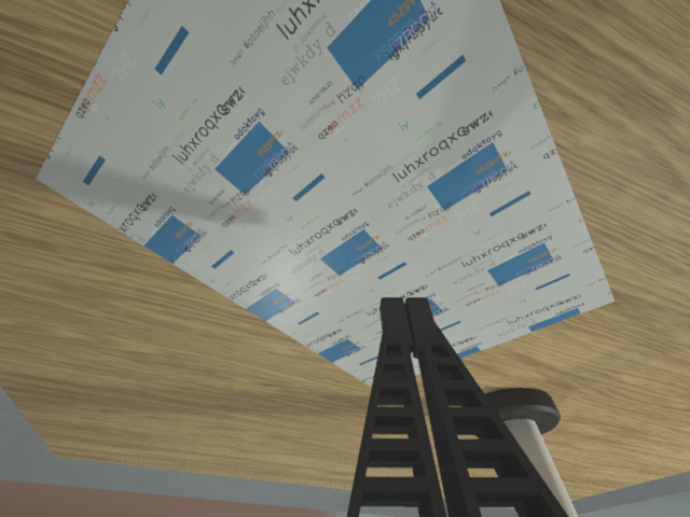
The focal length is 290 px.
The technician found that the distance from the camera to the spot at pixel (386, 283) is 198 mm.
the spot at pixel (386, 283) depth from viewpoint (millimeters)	198
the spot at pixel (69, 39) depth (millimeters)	114
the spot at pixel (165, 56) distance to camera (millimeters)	117
